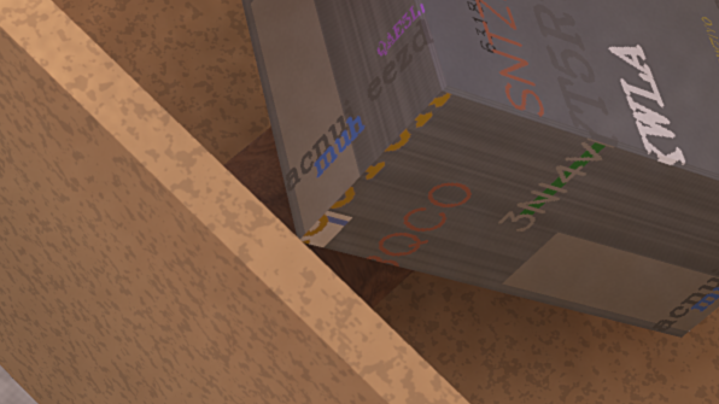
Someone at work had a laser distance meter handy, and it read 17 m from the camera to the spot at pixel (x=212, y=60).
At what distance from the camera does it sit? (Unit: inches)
About 17 inches, going by the photo. Is 17 m a typo?

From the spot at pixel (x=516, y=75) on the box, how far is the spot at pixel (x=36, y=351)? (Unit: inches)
4.2 inches

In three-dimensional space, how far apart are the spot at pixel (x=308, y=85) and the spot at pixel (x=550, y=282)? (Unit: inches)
2.4 inches

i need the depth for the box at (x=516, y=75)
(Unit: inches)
13.2 inches

